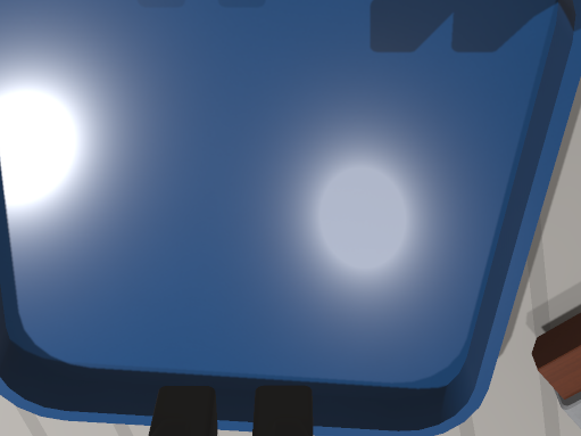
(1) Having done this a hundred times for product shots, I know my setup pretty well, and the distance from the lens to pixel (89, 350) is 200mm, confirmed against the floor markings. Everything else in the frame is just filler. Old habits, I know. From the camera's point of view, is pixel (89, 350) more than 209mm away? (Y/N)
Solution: N
